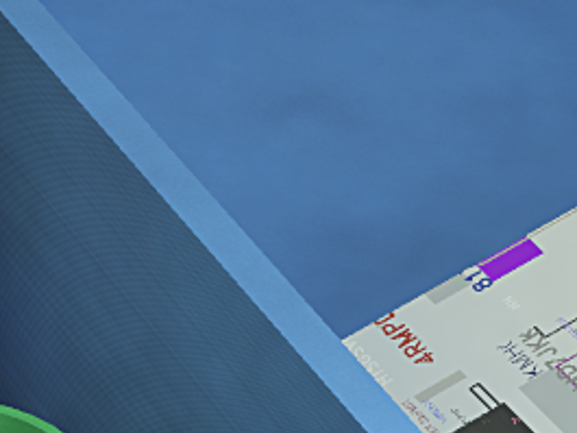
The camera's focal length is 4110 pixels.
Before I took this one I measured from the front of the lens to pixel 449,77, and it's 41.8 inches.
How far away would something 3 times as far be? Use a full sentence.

Going by the figure you gave, it's 125.4 inches.

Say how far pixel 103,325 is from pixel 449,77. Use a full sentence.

A straight line from pixel 103,325 to pixel 449,77 would be 9.3 inches long.

